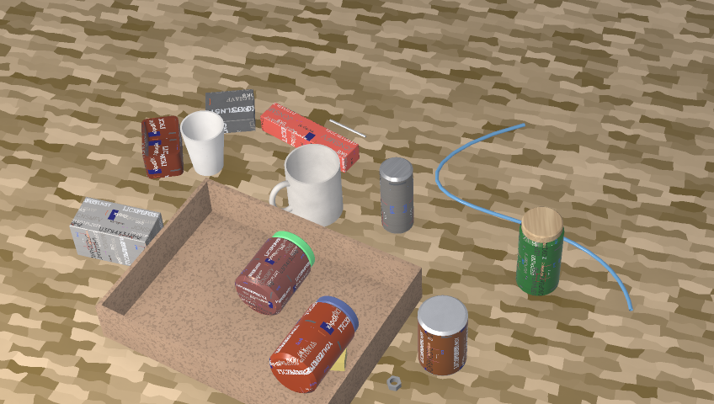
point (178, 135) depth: 2.4 metres
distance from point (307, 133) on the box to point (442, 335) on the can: 0.53 metres
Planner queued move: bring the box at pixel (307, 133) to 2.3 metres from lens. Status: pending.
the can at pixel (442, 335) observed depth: 2.03 metres
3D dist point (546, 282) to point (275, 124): 0.57 metres
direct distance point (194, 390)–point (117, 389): 0.12 metres
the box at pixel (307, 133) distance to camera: 2.41 metres
